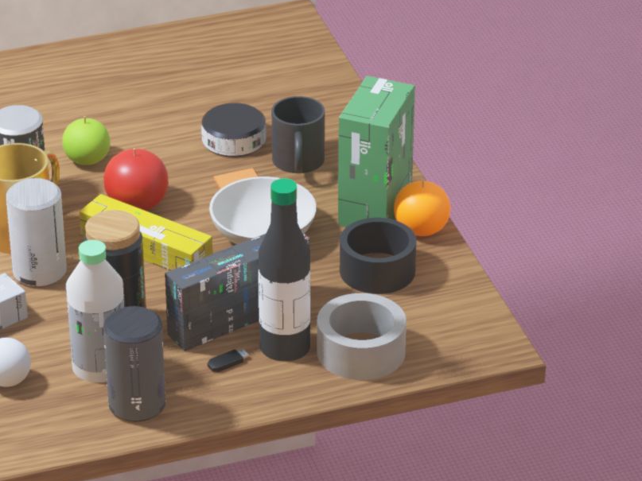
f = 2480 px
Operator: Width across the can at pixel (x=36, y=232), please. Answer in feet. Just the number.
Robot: 0.2
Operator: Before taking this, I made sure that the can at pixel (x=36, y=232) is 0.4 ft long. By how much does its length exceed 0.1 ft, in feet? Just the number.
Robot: 0.3
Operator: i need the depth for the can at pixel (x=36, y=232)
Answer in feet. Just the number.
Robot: 9
